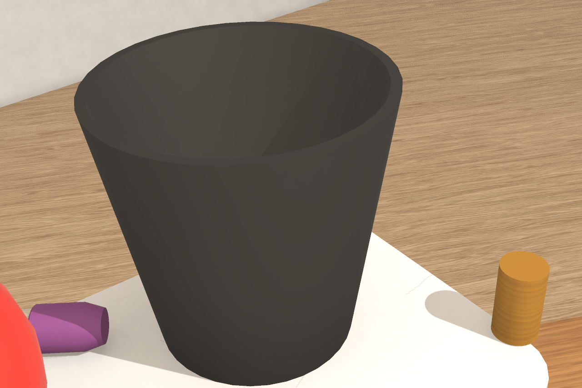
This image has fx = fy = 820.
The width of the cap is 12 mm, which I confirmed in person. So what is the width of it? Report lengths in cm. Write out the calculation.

True size ≈ 1.2 cm (as stated)
No estimate is needed, so the answer is 1.2 cm.
